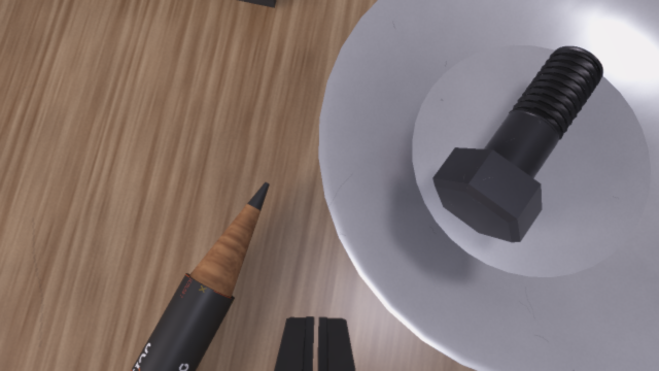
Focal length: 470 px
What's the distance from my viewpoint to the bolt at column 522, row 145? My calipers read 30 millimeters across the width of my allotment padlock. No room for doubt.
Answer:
156 millimeters
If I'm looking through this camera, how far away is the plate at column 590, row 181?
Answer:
180 millimeters
